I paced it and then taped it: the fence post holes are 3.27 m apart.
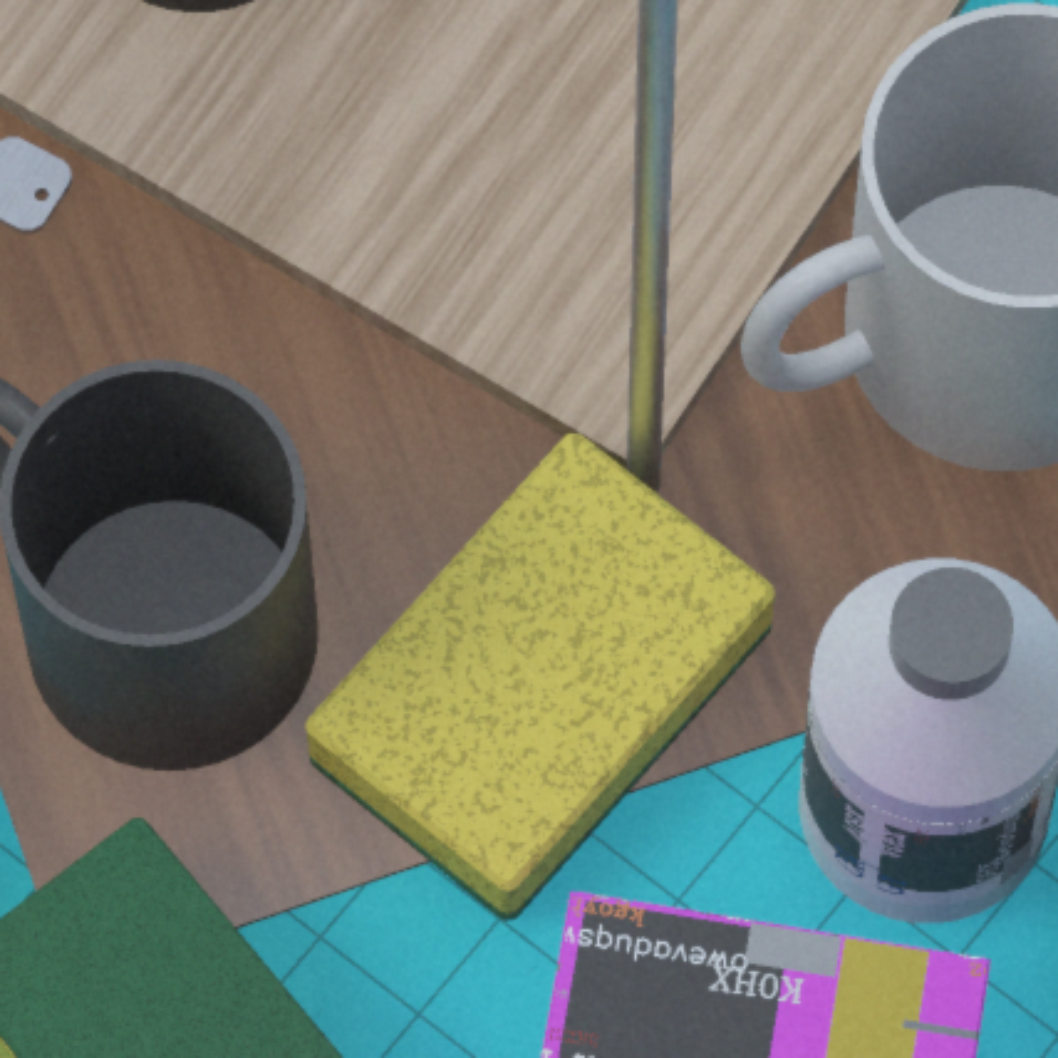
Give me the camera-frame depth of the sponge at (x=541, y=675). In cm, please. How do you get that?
Real span: about 11.2 cm
Edges: (399, 833), (680, 516)
Apparent span = sqrt((680 - 399)^2 + (833 - 516)^2) = 424 px
Focal length: about 6790 px
Depth = focal length * real span / apparent span = 6790 * 11.2 / 424 = 179.4 cm
